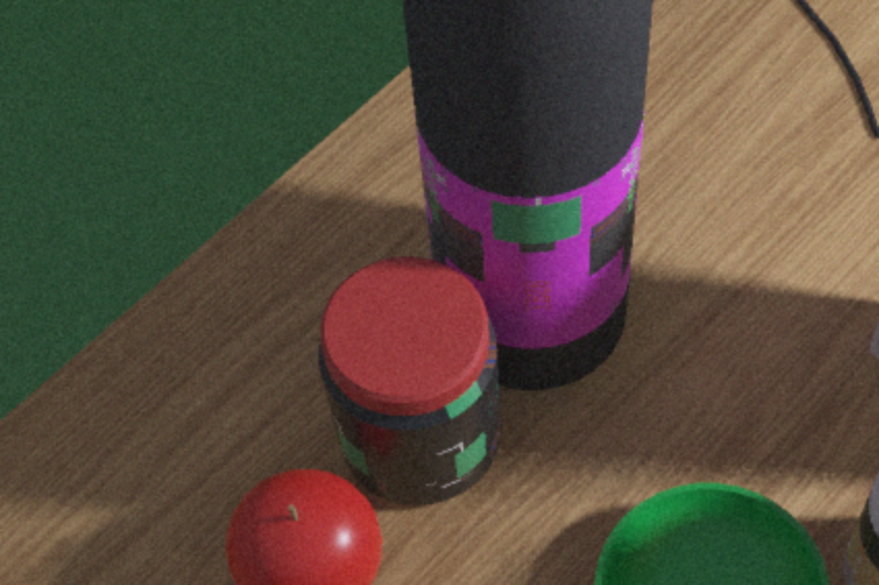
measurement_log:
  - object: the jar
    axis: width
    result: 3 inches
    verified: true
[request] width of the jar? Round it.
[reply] 3 inches wide.
